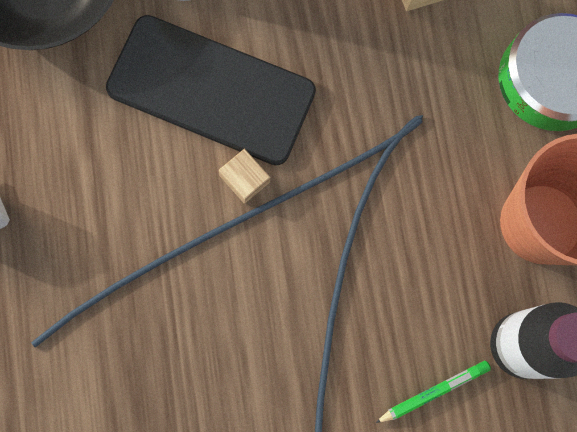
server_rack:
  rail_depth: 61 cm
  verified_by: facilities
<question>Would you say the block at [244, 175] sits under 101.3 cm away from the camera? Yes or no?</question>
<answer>yes</answer>
